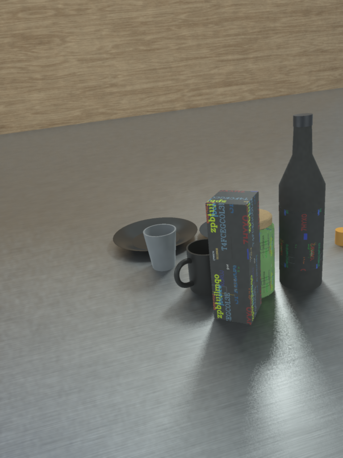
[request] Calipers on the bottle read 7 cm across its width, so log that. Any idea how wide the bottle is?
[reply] 7 cm, as you mentioned.
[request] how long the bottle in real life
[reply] It's 29 cm long.
